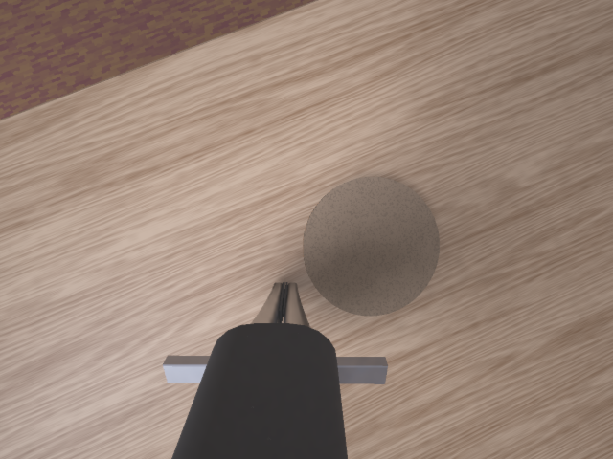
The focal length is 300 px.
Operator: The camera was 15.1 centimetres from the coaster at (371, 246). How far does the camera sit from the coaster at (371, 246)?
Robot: 15.1 centimetres.
